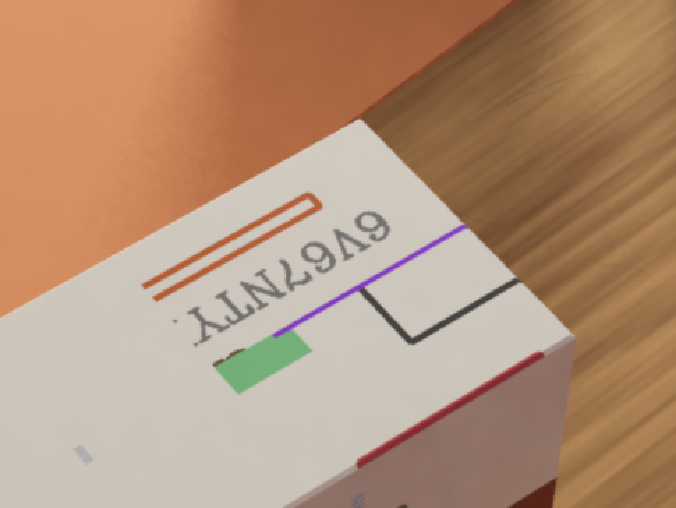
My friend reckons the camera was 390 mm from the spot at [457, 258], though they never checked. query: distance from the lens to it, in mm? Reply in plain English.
The camera depth at the spot at [457, 258] is 602 mm.
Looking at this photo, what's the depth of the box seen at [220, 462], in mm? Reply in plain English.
The camera sees the box seen at [220, 462] at a depth of 572 mm.
